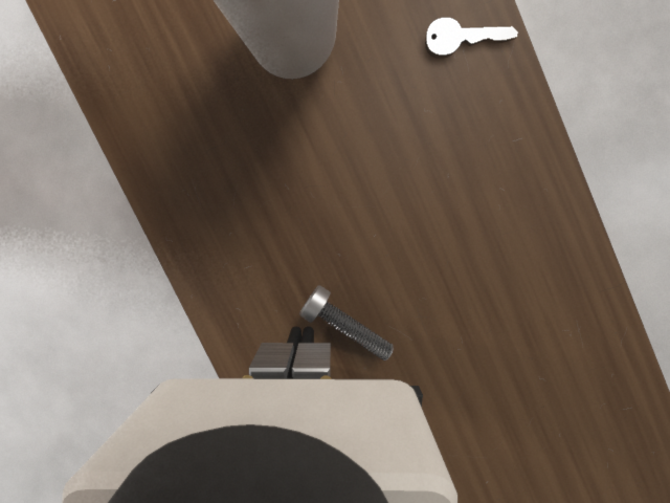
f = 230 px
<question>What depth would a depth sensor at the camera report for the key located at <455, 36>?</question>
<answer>13.7 centimetres</answer>
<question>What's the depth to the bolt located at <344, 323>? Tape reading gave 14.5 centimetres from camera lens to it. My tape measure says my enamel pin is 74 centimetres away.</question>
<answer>14.5 centimetres</answer>
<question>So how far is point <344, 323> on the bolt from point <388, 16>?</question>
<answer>19.5 centimetres</answer>
